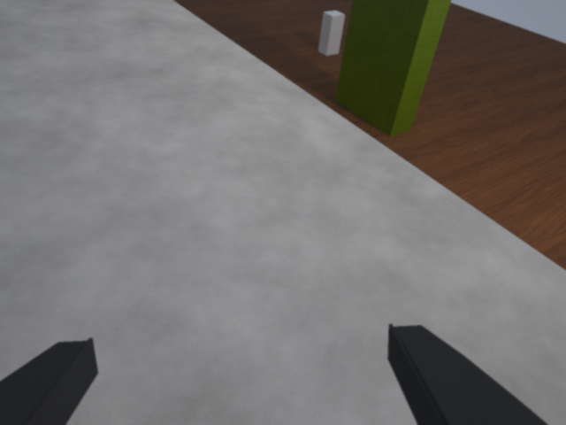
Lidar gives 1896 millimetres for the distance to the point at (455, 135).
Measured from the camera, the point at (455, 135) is 1896 millimetres away.
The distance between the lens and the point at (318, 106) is 358 millimetres.
